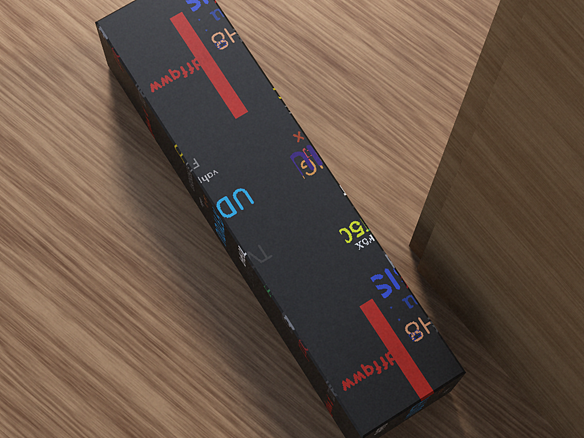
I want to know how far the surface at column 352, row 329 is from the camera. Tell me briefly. Around 440 mm.
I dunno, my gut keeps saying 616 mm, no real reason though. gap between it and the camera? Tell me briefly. 440 mm, roughly.
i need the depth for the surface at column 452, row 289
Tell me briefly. Roughly 466 mm.
